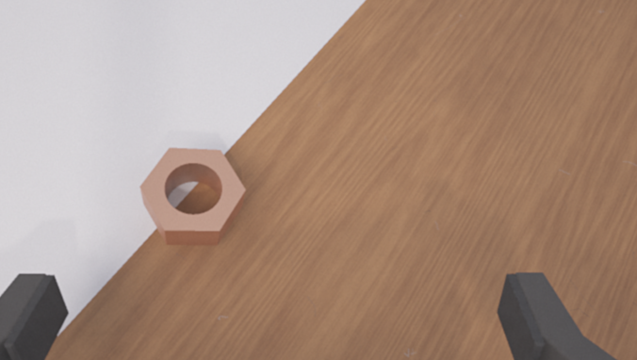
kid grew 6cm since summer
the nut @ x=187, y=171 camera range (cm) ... 16.3
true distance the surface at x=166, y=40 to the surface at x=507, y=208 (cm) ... 13.4
